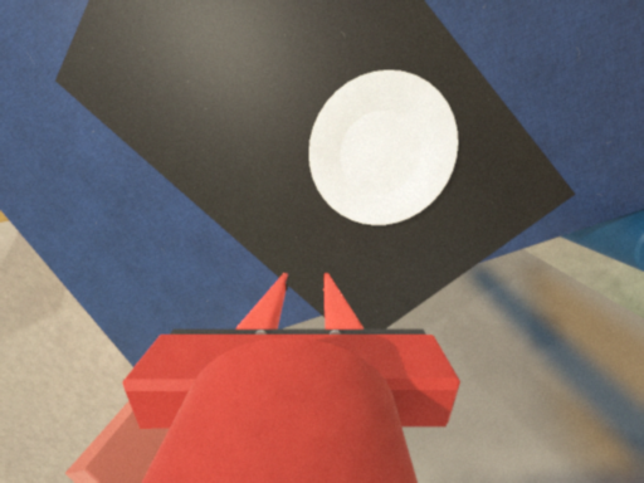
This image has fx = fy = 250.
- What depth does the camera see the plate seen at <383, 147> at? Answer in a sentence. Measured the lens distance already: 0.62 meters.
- Relative to the camera, the plate seen at <383, 147> sits at a depth of 0.62 meters.
